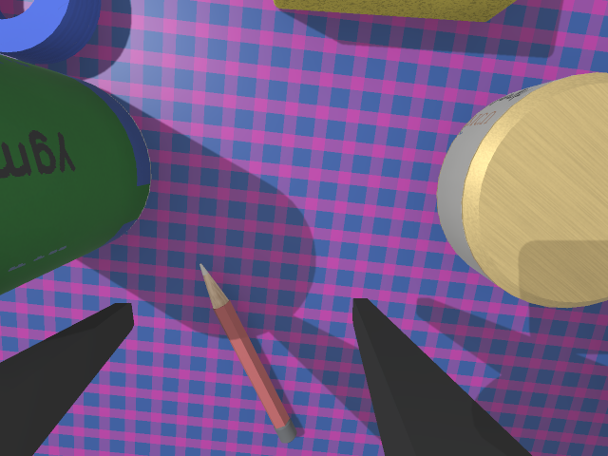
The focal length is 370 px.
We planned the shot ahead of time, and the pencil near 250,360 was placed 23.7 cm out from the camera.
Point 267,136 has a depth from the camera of 21.9 cm.
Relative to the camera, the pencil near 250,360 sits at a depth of 23.7 cm.
